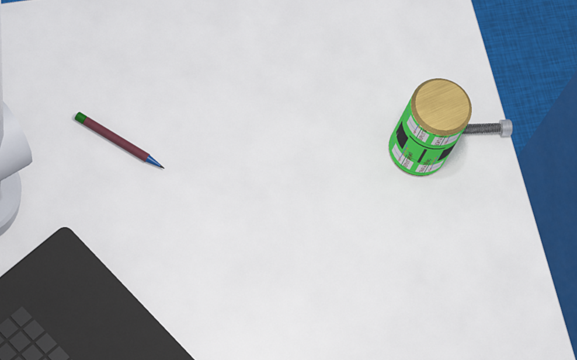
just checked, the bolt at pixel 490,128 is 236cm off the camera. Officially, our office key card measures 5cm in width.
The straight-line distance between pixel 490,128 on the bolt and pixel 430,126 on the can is 15cm.
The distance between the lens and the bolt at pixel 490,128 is 236cm.
